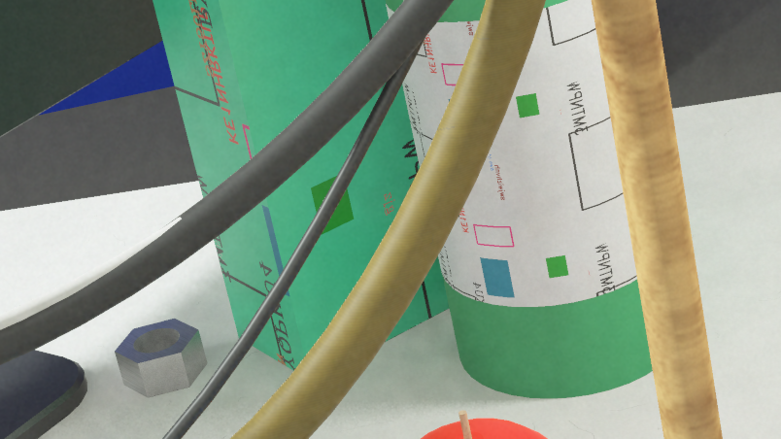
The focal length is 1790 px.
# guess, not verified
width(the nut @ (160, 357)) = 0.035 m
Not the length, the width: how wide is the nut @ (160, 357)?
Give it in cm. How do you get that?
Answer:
Depth ≈ 75.8 cm
Edge pixels: (120, 368), (202, 347)
Apparent size = sqrt((202 - 120)^2 + (368 - 347)^2) = 85 px
Physical size = depth * apparent size / focal length = 75.8 * 85 / 1790 = 3.6 cm
